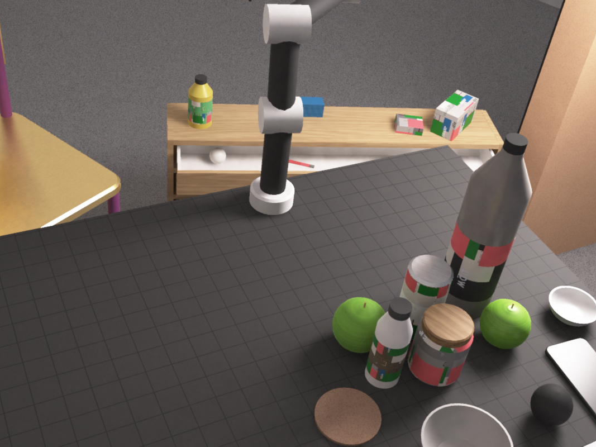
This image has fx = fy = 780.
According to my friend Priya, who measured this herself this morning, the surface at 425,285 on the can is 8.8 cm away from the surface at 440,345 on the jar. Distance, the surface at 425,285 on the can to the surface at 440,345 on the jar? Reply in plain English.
The segment joining the surface at 425,285 on the can and the surface at 440,345 on the jar has a length of 8.8 cm.
